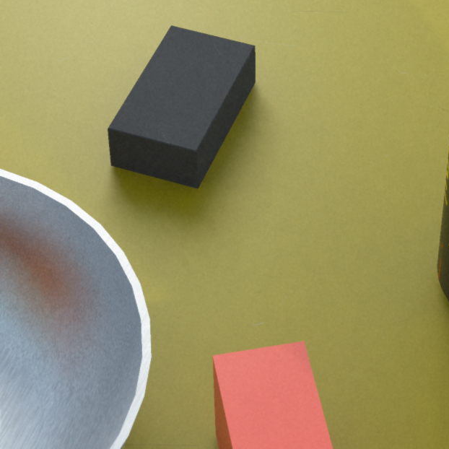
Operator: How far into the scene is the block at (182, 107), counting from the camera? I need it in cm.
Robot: 70.7 centimeters
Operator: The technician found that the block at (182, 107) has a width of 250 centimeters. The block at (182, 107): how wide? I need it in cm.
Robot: That 250 centimeters doesn't fit this picture. I'd estimate 4.4 centimeters.
